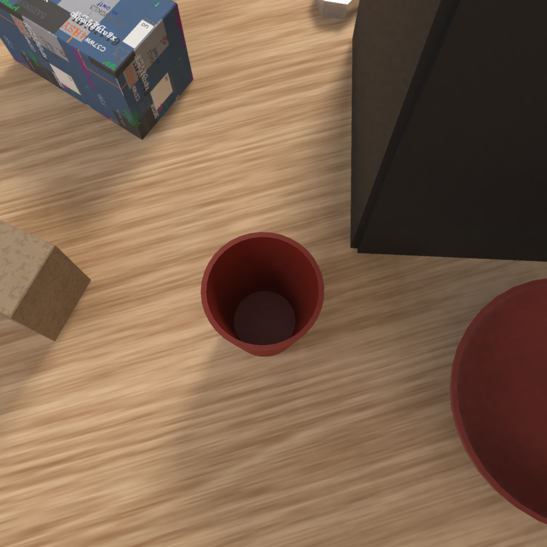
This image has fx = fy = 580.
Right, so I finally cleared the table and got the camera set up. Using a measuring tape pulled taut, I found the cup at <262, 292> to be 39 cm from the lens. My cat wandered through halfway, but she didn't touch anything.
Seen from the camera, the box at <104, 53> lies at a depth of 35.8 cm.
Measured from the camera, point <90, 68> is 37.1 cm away.
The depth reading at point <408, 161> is 27.7 cm.
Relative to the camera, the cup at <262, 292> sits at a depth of 39 cm.
